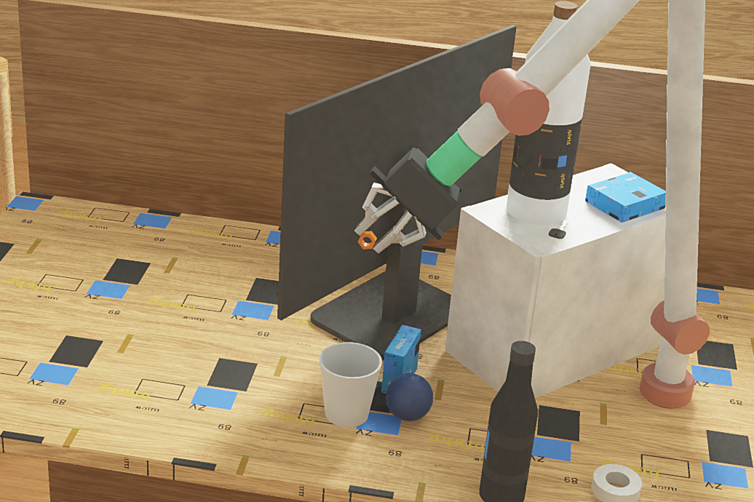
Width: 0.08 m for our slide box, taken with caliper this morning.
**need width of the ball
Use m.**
0.06 m

